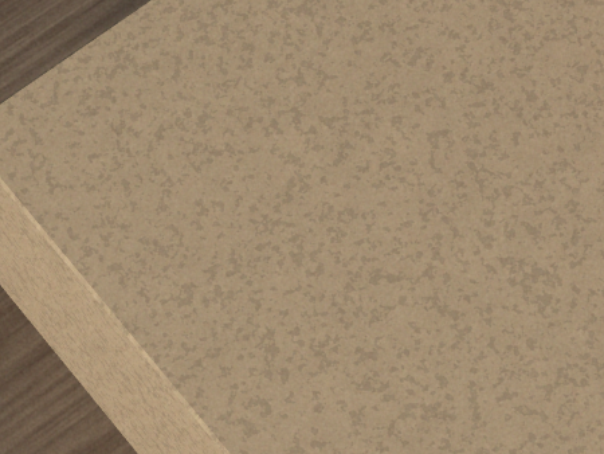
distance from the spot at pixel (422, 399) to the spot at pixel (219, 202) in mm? 62 mm.
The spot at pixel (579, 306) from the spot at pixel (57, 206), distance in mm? 113 mm.
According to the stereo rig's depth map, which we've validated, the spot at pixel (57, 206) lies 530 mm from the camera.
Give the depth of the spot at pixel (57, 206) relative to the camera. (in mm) 530 mm.
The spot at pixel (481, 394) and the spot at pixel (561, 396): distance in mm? 18 mm.
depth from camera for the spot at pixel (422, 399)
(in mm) 513 mm.
